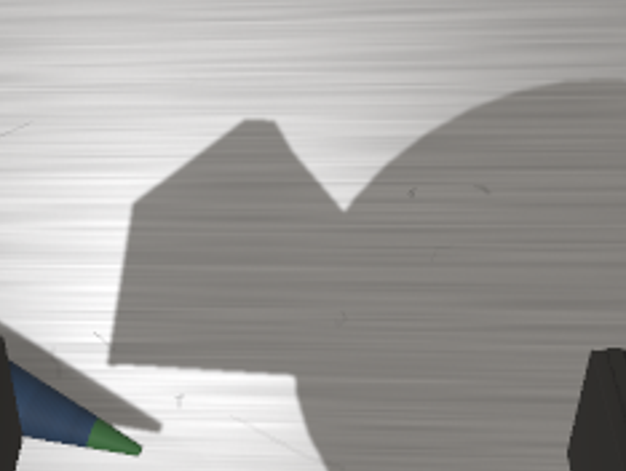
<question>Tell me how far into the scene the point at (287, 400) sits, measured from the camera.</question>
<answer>0.216 meters</answer>
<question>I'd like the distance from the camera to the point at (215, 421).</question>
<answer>0.217 meters</answer>
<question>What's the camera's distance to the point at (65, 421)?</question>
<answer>0.206 meters</answer>
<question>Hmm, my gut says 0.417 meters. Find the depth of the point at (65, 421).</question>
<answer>0.206 meters</answer>
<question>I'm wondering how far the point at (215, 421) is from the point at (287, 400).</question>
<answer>0.014 meters</answer>
